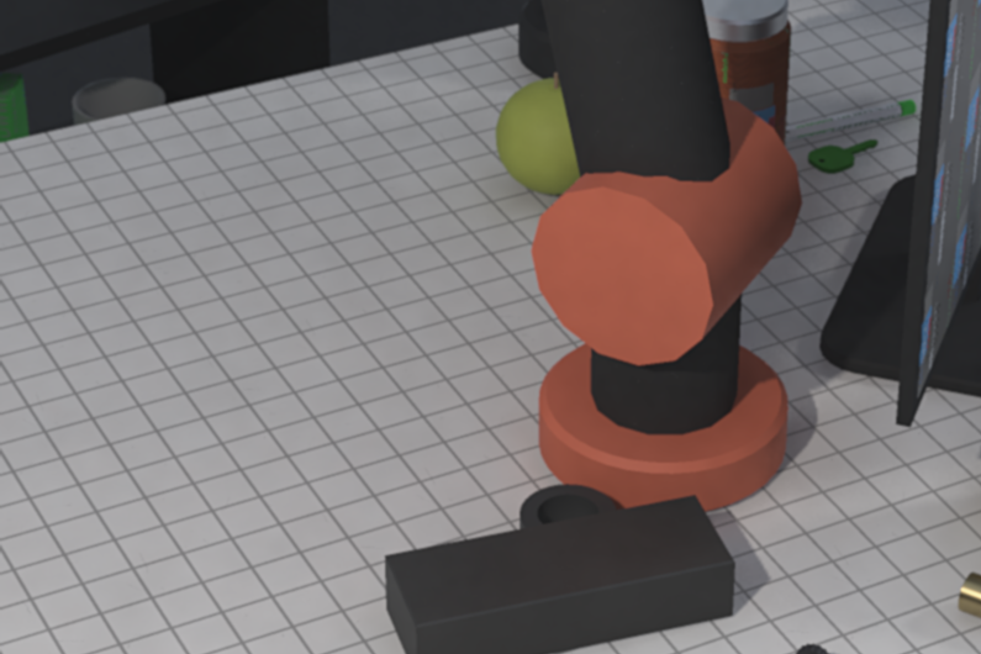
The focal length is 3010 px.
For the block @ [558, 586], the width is 7 centimetres.
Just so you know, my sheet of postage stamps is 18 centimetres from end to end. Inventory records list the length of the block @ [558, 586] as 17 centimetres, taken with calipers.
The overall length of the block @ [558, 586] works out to 17 centimetres.
